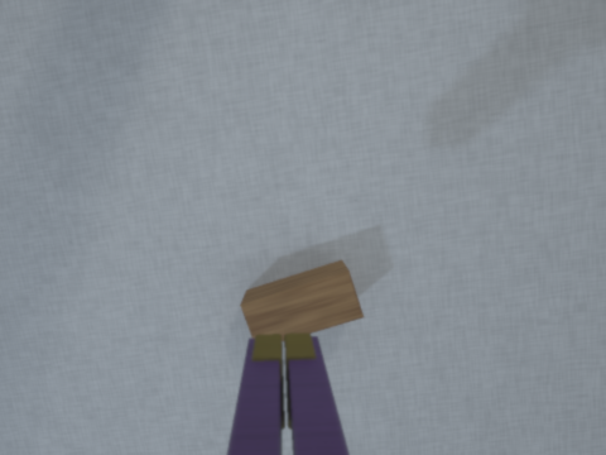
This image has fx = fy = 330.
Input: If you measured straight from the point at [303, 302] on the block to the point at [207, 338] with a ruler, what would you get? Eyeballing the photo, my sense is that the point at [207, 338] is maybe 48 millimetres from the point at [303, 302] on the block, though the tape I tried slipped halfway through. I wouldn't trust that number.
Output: Approximately 89 millimetres.
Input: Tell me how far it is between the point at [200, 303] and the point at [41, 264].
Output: Approximately 124 millimetres.
